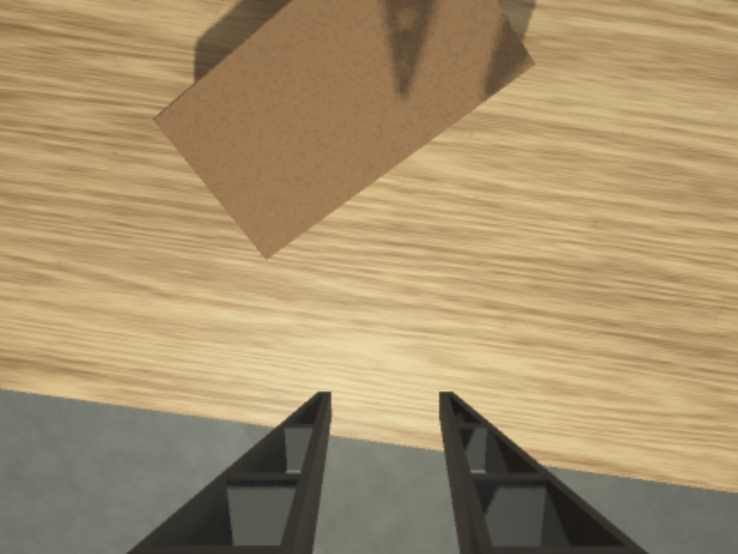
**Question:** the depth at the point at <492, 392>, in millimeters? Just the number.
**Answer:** 303

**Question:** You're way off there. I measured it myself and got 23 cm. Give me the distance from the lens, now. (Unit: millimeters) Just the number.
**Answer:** 230

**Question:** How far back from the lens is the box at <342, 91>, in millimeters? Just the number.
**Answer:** 164

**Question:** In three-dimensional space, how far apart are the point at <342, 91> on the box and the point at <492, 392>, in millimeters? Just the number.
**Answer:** 137

